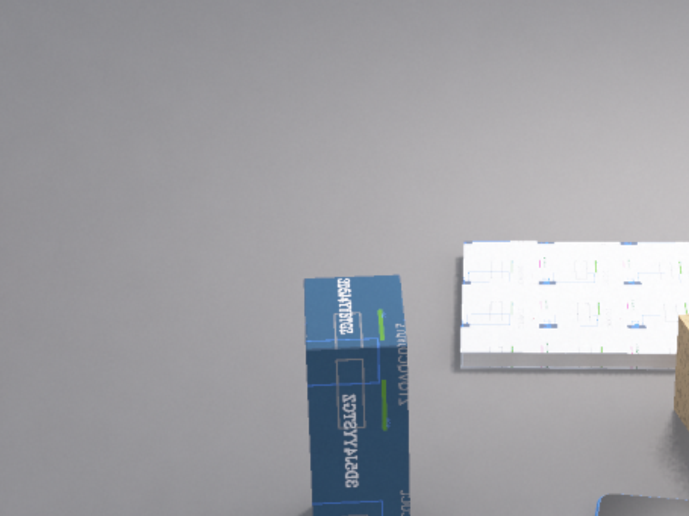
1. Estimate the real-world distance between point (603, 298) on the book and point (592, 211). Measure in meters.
0.17 m
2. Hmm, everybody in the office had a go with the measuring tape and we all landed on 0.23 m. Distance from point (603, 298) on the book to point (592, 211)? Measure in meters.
0.23 m
